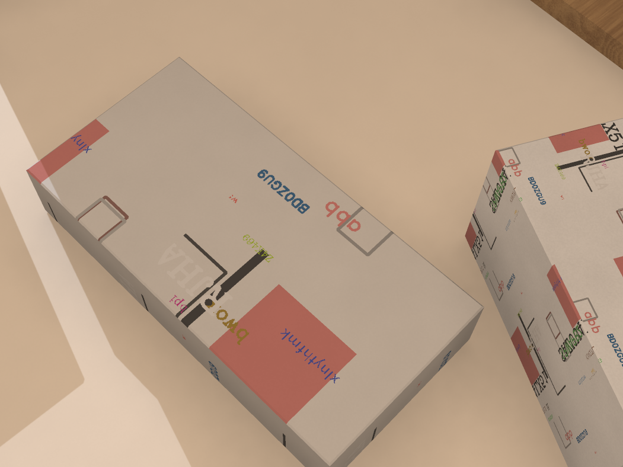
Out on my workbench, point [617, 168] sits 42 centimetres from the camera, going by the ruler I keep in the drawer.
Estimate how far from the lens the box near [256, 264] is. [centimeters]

44.1

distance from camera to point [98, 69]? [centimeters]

55.4

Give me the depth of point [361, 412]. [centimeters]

40.5

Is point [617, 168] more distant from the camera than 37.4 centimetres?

yes

